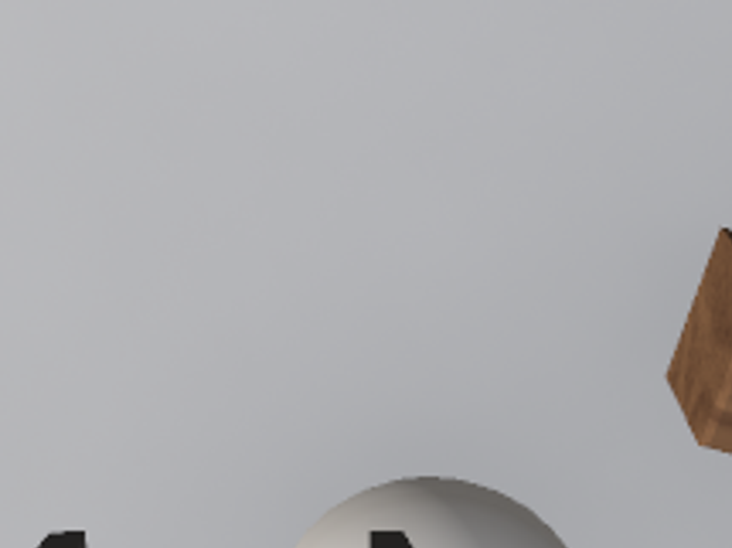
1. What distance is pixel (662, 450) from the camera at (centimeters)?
24.1
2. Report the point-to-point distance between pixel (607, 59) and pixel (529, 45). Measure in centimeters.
1.2
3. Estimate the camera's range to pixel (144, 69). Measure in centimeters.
21.9
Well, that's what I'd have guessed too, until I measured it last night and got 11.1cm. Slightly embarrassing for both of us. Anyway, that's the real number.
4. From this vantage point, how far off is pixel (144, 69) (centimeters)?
11.1
